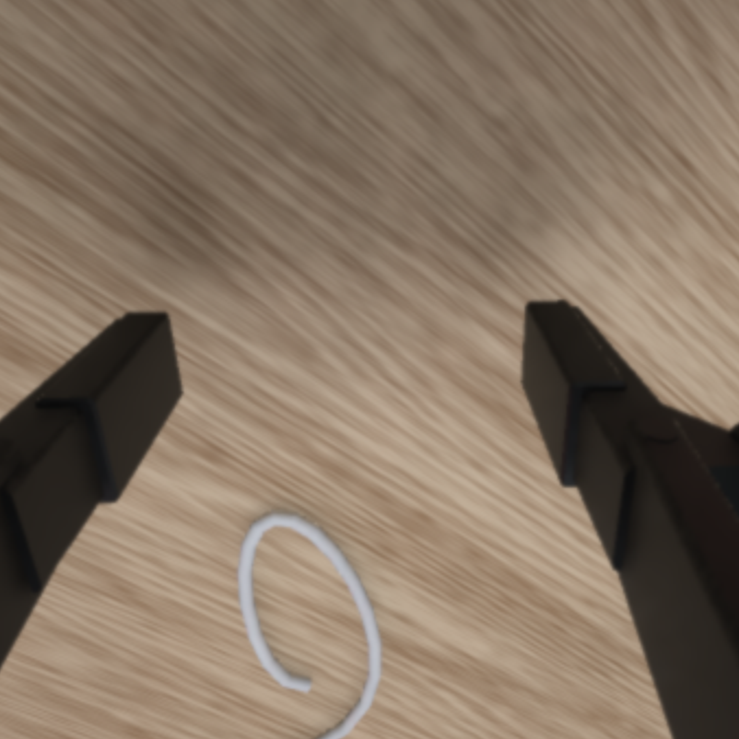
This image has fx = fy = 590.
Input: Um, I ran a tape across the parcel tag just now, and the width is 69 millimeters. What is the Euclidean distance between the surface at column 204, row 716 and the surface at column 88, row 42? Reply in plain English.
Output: ~235 millimeters
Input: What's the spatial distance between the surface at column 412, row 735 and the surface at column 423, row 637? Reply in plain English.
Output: Just about 57 millimeters.
